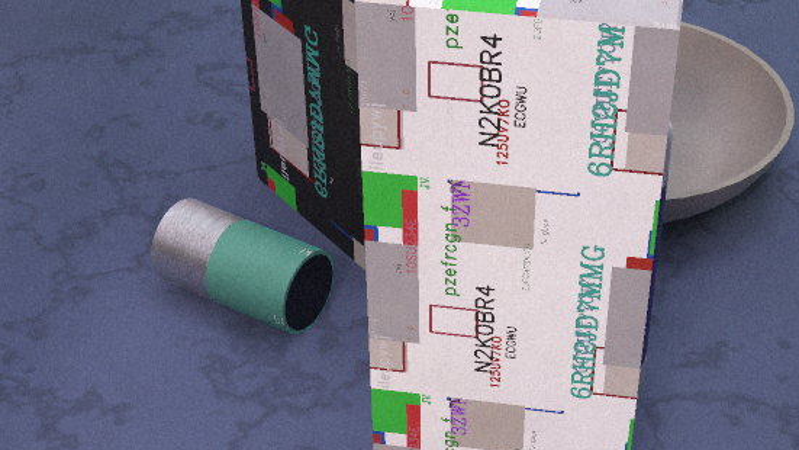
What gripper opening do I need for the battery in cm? 3.2 cm
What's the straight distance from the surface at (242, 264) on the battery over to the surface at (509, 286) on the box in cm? 19.1 cm
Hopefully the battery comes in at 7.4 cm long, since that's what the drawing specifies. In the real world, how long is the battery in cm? 6.8 cm
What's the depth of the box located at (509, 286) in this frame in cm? 38.6 cm
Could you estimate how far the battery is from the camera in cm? 55.3 cm
